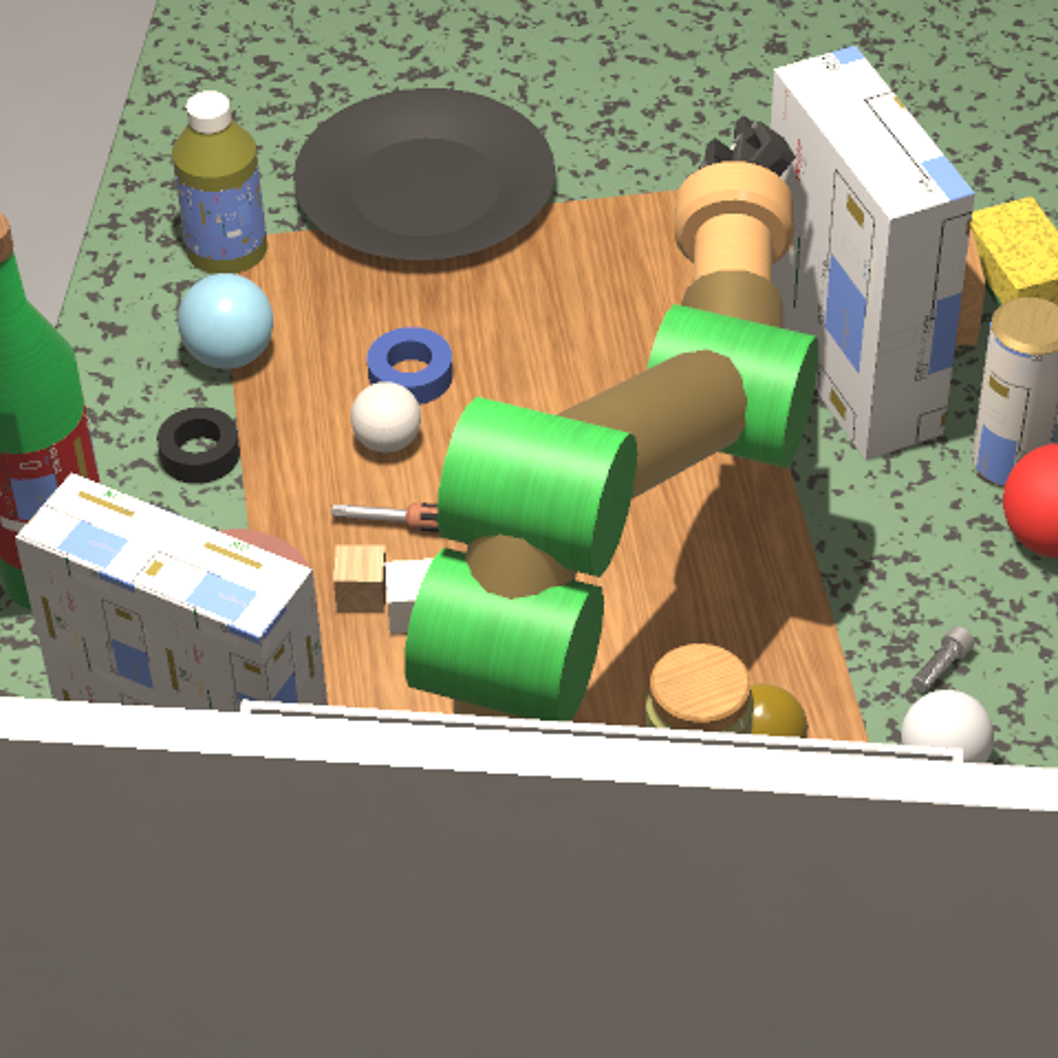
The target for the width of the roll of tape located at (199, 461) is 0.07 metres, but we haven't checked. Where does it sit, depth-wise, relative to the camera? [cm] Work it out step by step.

Physical size ≈ 5.4 cm
Edge pixels: (159, 446), (239, 446)
Apparent size = 239 - 159 = 80 px
Focal length ≈ 2800 px
Depth = focal length · physical size / apparent size = 2800 · 5.4 / 80 = 189.0 cm
